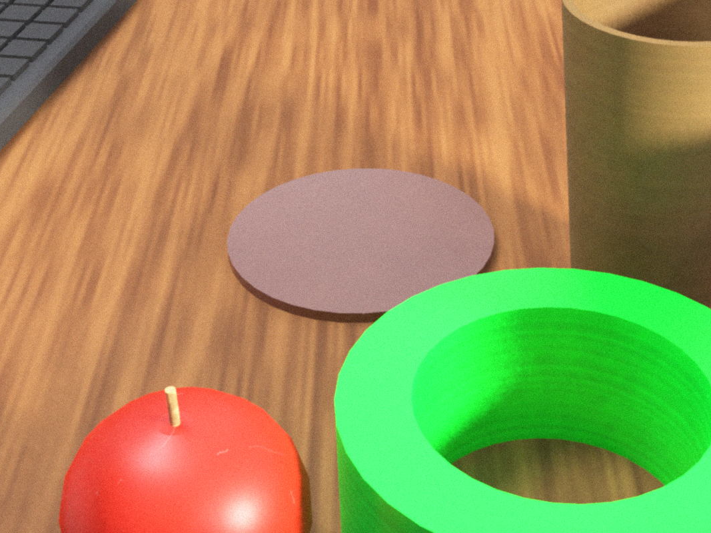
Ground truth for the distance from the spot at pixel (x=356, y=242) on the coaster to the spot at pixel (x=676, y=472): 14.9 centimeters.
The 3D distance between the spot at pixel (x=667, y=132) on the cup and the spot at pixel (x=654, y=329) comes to 5.6 centimeters.
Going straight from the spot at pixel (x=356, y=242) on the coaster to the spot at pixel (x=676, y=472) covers 14.9 centimeters.
